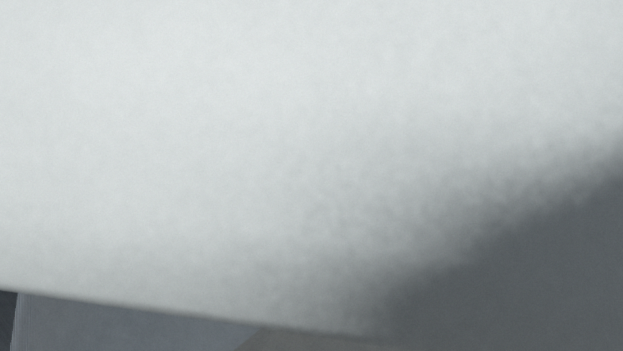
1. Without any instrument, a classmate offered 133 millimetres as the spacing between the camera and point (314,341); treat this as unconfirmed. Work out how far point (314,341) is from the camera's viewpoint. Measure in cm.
~52.8 centimetres
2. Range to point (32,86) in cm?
~37.5 centimetres
